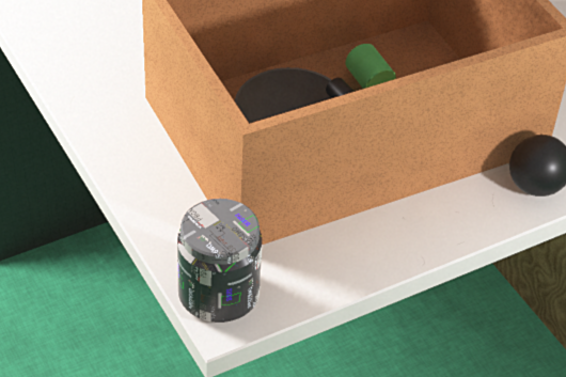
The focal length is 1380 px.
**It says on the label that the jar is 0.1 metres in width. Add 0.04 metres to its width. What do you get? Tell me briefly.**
Going by the figure you gave, it's 0.14 metres.

